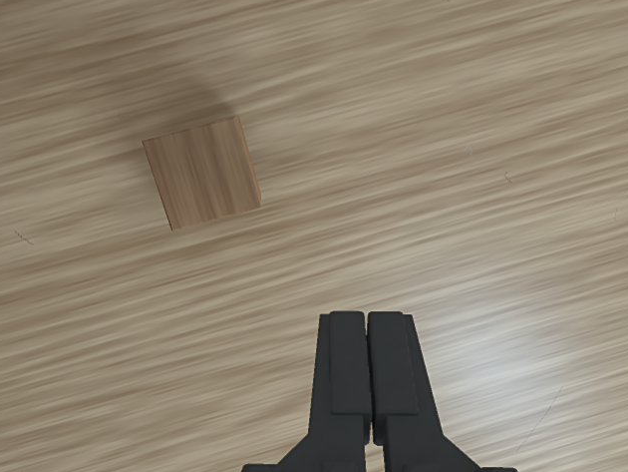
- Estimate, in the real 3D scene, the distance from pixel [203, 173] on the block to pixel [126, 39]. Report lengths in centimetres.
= 6.1
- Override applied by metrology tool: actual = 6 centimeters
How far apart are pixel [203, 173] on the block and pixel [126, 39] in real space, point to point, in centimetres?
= 6
